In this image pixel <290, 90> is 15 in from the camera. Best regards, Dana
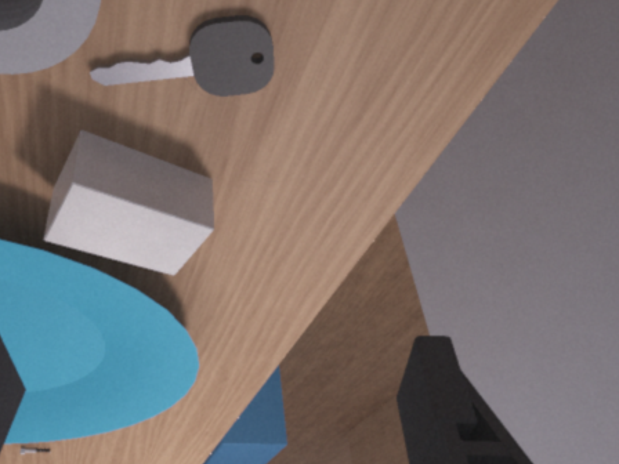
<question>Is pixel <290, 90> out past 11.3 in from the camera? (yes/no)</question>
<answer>Yes.</answer>
